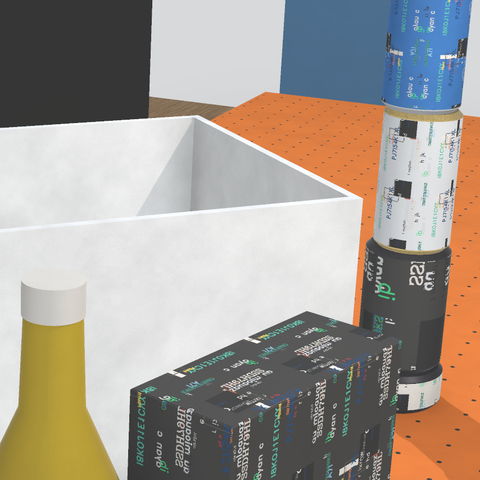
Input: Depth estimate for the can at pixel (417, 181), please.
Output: around 115.7 centimeters
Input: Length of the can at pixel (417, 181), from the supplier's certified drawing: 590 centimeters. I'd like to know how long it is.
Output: 590 centimeters can't be right. It looks like about 12 centimeters.
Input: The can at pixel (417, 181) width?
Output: around 6.5 centimeters
